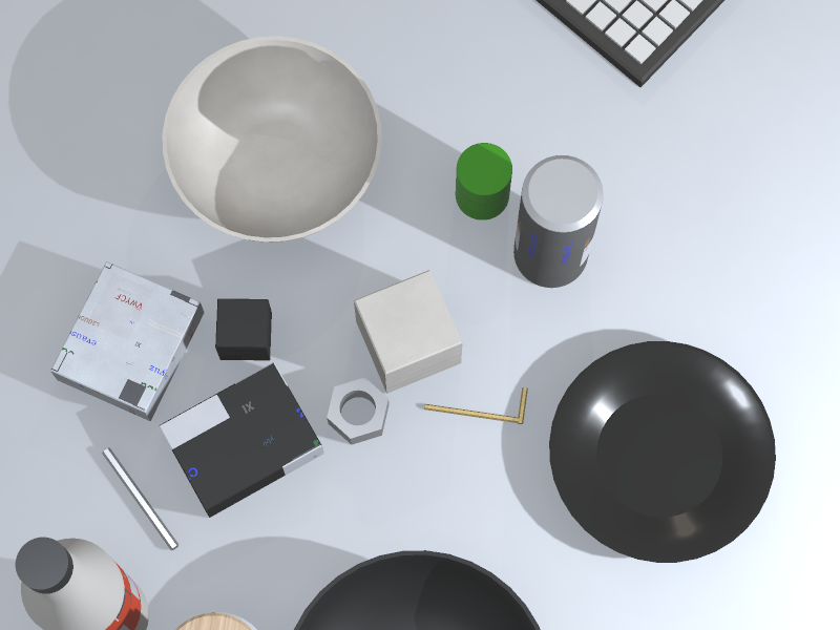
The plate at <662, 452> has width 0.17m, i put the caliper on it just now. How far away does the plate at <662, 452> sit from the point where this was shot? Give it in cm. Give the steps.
Actual span ≈ 17.0 cm (given)
Edges: (549, 452), (775, 452)
Span in the image = 775 - 549 = 226 px
Focal length ≈ 1990 px
Distance from the camera = focal length × actual span / span in the image = 1990 × 17.0 / 226 = 149.7 cm
